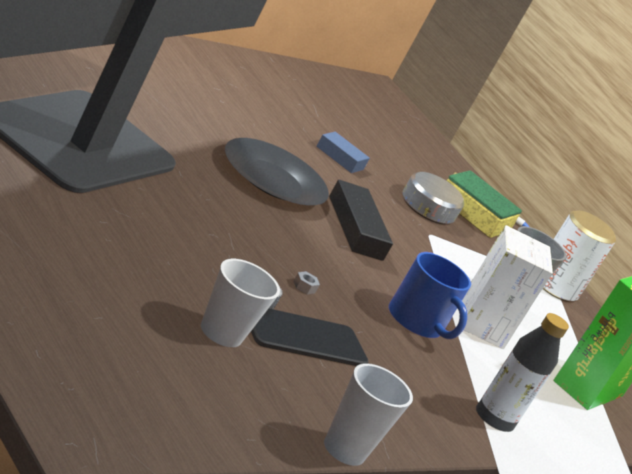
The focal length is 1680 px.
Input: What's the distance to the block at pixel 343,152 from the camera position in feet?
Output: roughly 7.7 ft
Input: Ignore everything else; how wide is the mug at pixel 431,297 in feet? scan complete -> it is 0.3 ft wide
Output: 0.3 ft
